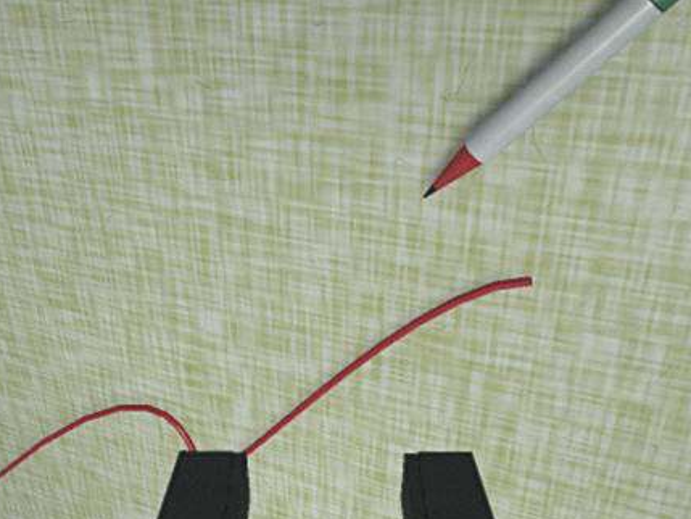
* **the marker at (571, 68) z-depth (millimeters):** 288
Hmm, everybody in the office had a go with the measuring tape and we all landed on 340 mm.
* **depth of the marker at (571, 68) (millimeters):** 340
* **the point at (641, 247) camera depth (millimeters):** 382
